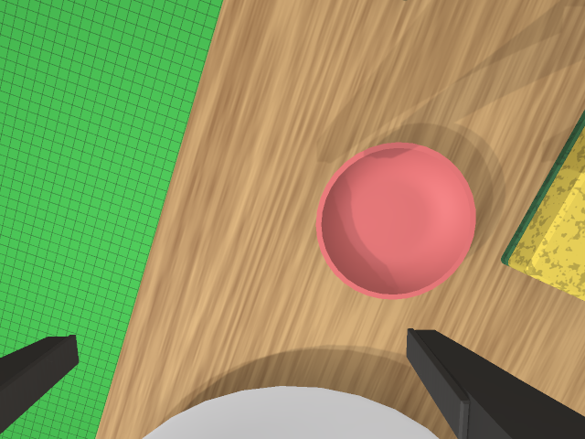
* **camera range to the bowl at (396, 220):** 0.196 m.
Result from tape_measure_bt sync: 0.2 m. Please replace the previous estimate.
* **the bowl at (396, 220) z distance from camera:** 0.2 m.
